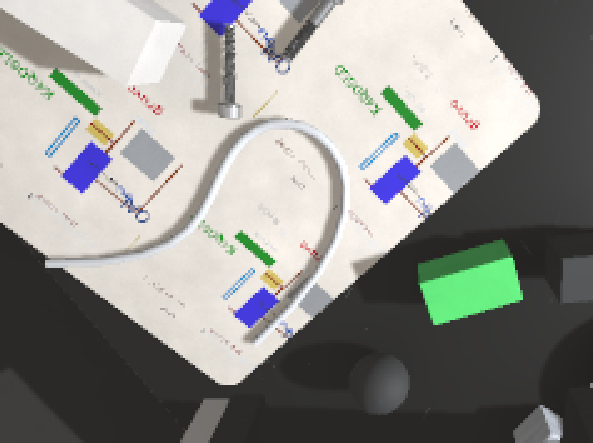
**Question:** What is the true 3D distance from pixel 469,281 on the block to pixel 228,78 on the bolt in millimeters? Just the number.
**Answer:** 207

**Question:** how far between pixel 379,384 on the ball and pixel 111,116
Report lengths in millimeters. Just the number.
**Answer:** 261

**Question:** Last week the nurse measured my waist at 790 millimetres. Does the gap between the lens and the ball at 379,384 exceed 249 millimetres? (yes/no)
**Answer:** yes

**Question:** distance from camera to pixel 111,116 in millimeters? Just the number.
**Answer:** 390

